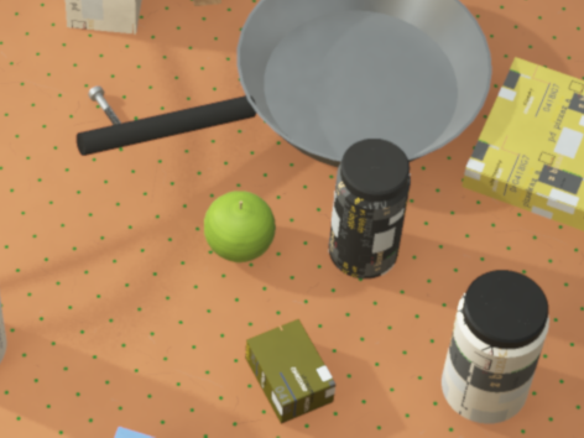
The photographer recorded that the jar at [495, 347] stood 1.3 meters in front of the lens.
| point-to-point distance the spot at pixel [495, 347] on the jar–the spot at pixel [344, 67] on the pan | 0.34 meters |
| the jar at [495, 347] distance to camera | 1.3 meters |
